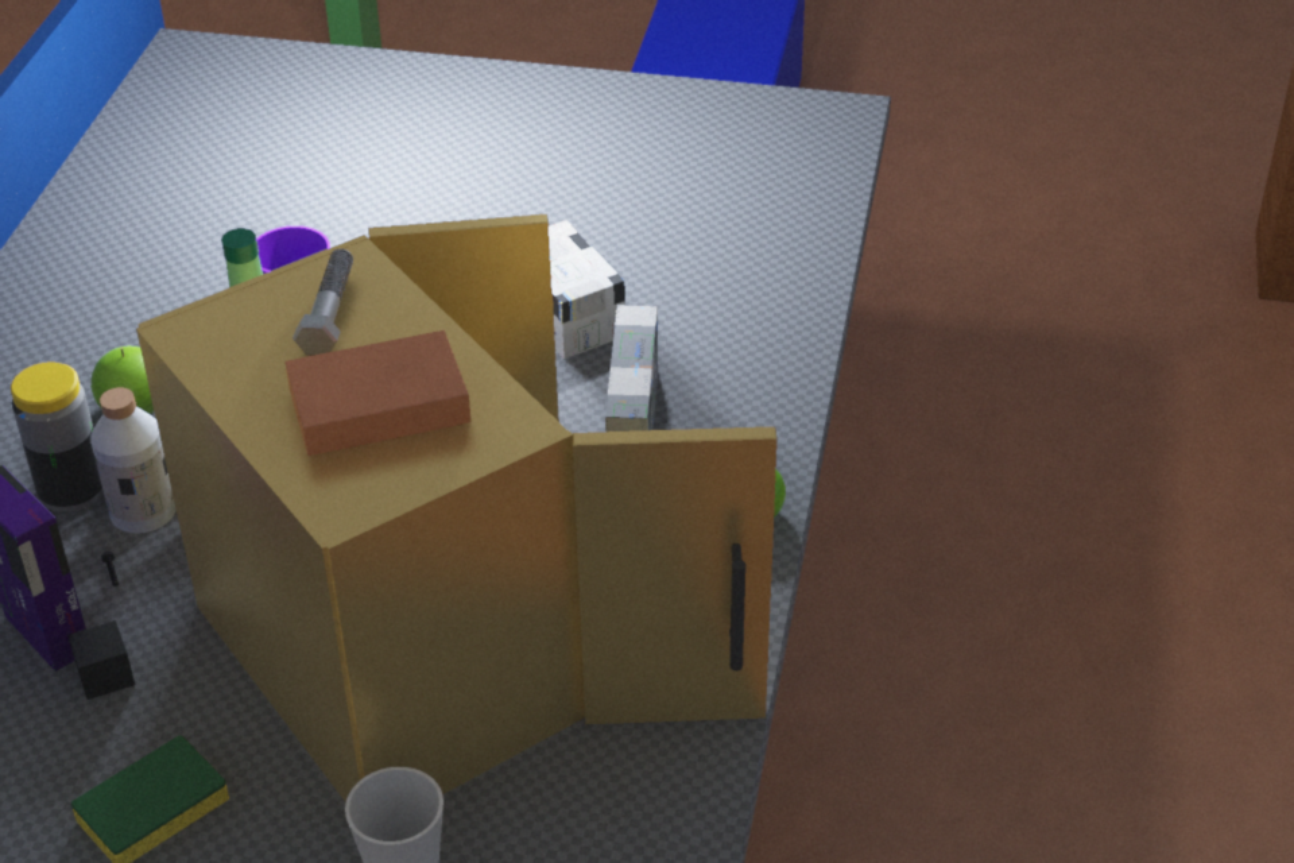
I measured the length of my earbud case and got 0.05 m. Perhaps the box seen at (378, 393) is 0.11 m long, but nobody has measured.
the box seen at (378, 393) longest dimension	0.13 m
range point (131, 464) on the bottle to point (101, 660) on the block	0.21 m
